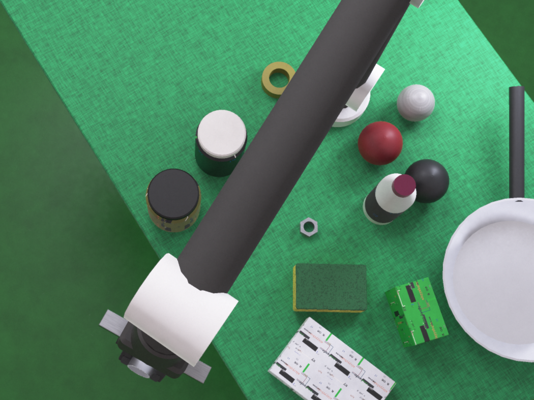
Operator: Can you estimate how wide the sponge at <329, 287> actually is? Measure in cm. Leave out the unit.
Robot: 7
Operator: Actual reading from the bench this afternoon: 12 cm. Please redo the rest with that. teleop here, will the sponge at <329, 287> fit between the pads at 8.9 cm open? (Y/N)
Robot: N
